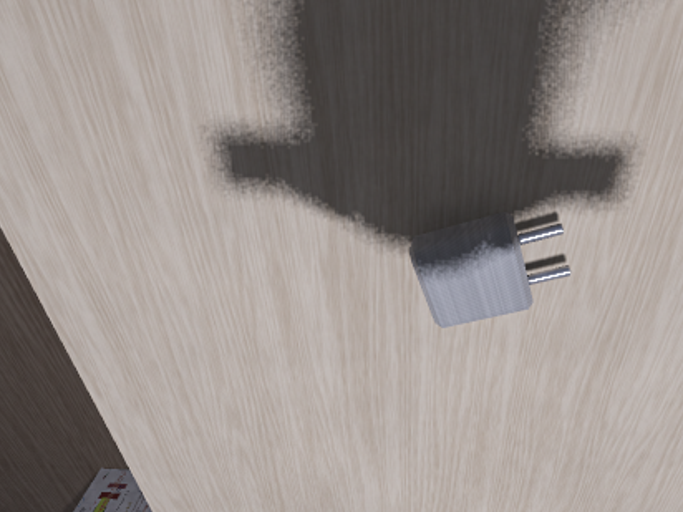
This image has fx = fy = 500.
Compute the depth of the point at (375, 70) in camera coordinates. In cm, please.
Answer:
17
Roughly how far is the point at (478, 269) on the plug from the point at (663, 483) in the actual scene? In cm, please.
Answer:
19.1
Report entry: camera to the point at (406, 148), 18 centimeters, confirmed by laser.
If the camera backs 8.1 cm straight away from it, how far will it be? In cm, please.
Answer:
26.1
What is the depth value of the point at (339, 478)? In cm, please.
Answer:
28.9
